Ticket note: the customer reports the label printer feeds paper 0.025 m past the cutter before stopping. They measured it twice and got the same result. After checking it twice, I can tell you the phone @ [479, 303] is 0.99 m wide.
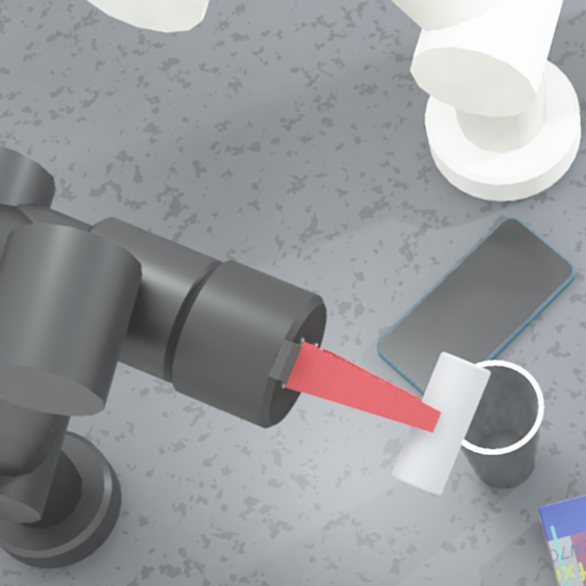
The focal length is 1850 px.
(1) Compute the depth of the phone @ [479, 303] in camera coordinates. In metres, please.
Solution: About 1.35 m.
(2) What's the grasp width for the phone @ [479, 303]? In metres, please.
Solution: I think there's been a mix-up: it looks like 0.07 m, not 0.99 m.
